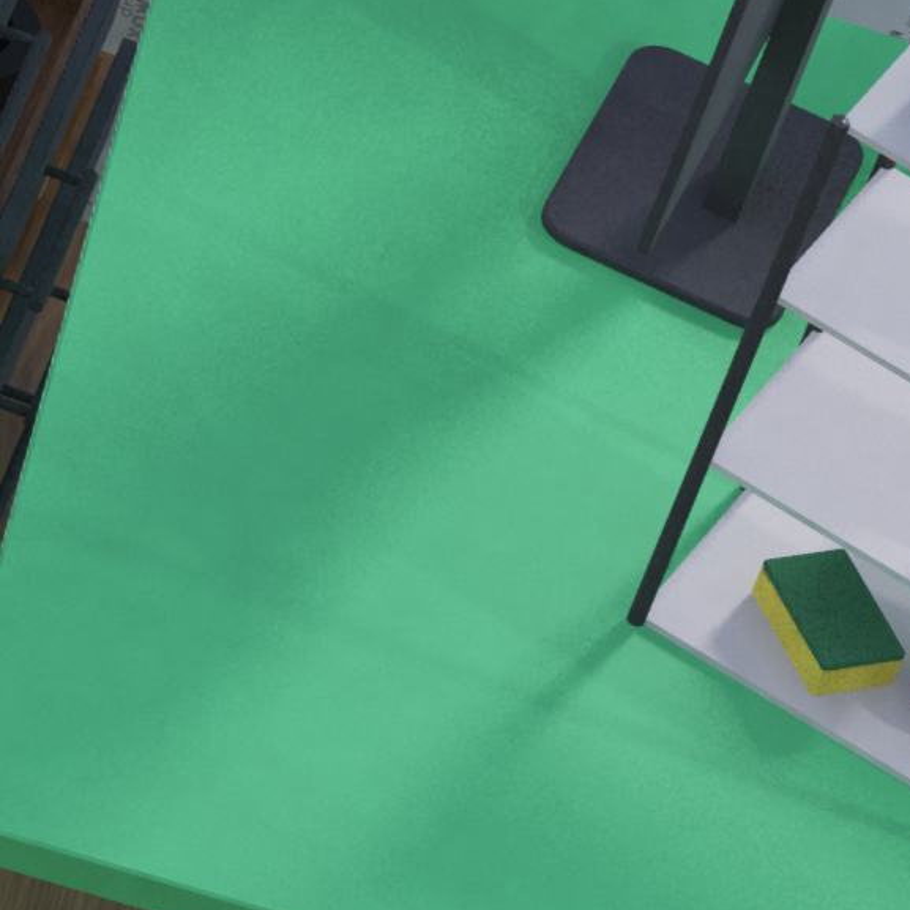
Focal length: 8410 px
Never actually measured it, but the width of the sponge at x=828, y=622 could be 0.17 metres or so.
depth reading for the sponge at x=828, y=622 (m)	5.21
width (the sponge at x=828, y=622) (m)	0.07
